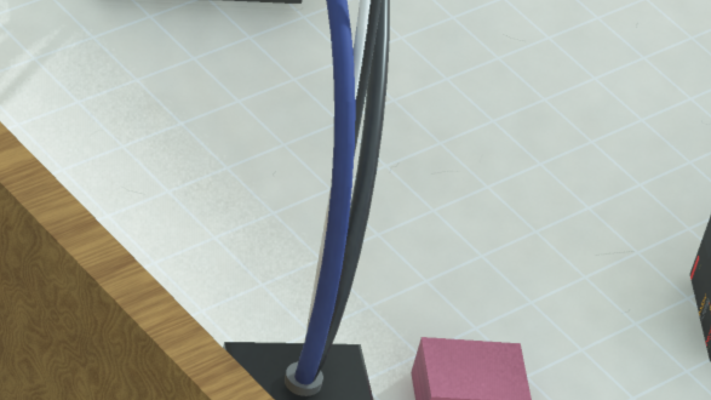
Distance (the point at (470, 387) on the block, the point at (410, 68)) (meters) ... 0.27
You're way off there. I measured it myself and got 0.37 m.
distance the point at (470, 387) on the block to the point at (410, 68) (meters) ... 0.37
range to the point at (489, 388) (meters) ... 2.34
